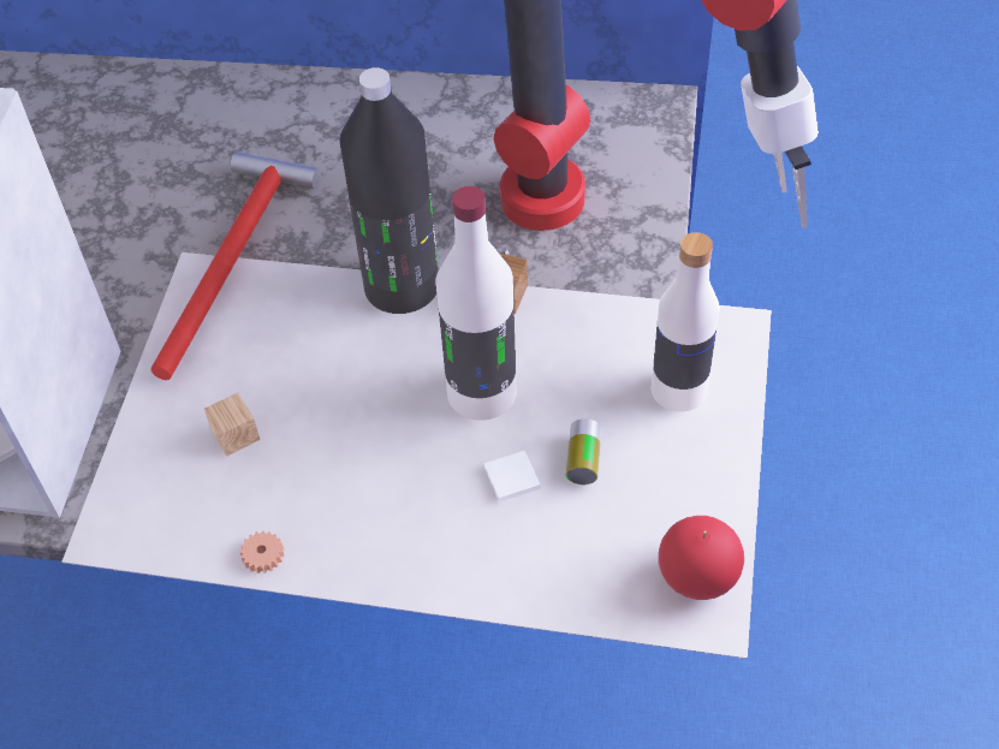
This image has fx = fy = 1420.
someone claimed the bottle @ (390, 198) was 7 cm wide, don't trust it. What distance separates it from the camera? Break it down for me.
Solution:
Physical span ≈ 8.4 cm
Endpoints: (349, 194), (429, 186)
Span in pixels = sqrt((429 - 349)^2 + (194 - 186)^2) = 80 px
Depth = focal length * physical span / span in pixels = 1420 * 8.4 / 80 = 149.1 cm
